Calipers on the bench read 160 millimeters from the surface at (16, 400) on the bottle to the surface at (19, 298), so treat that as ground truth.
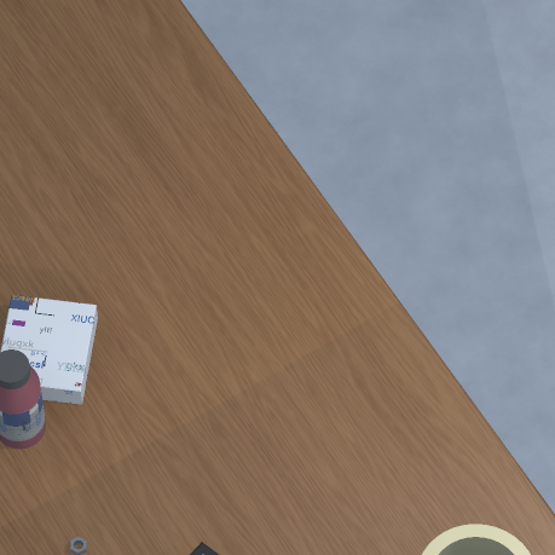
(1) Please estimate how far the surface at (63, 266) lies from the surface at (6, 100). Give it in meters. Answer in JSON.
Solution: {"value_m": 0.2}
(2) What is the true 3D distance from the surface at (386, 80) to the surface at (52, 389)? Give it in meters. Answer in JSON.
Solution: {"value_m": 1.53}
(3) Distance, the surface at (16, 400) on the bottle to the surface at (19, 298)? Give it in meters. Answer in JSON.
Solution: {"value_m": 0.16}
